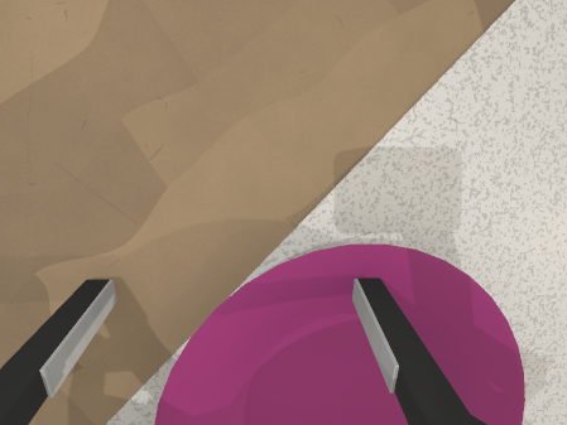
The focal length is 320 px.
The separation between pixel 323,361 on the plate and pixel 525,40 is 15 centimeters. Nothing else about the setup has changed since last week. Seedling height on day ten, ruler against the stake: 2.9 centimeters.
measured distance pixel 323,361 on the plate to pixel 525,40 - 15 centimeters
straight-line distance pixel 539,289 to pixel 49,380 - 18.5 centimeters
